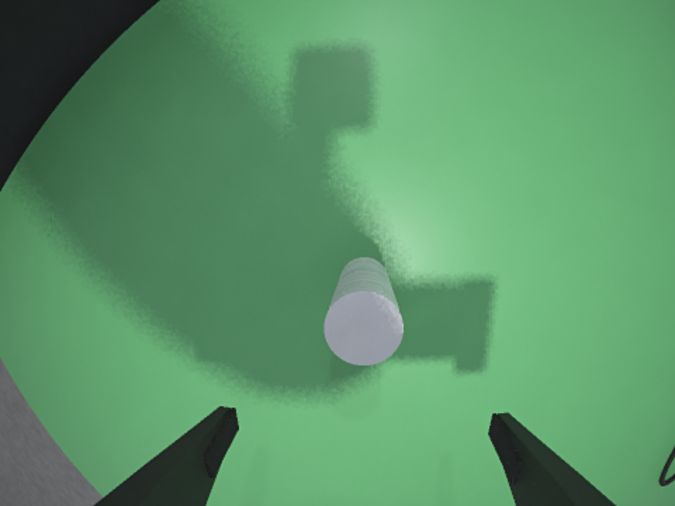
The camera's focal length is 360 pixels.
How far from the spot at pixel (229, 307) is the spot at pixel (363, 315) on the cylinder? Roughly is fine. 4 inches.
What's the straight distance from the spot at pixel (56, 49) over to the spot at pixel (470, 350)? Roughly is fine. 14 inches.
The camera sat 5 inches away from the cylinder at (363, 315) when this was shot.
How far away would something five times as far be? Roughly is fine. 25 inches.
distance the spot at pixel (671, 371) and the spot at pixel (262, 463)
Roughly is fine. 14 inches.
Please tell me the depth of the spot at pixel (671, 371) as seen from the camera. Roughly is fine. 8 inches.
